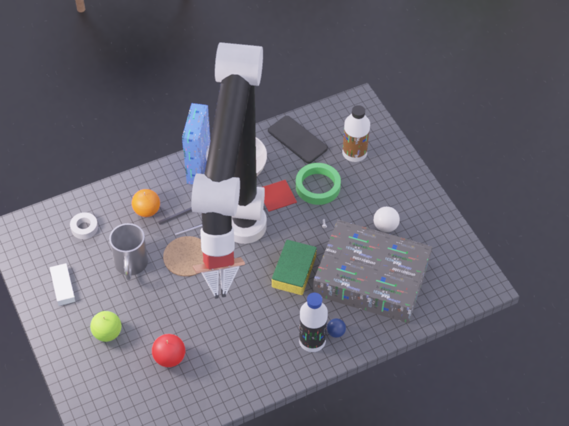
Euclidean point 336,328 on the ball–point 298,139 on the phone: 0.53 meters
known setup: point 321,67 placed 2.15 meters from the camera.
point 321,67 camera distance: 2.15 meters
